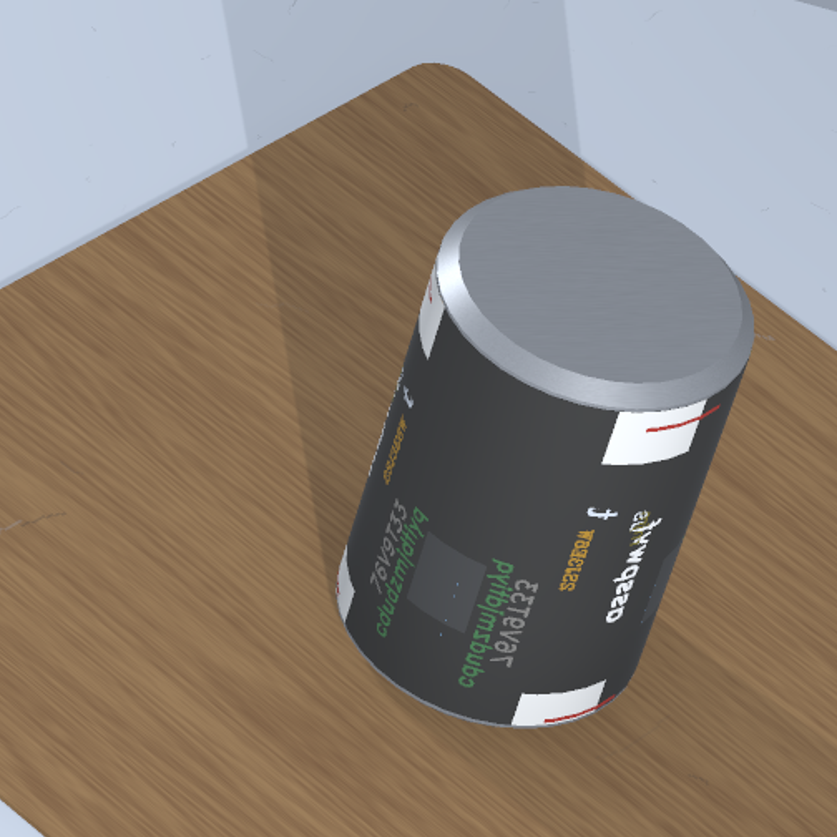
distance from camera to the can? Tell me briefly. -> Roughly 1.38 m from the viewpoint.
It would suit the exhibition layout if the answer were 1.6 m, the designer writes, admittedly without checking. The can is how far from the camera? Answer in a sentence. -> The camera is 1.38 m from the can.
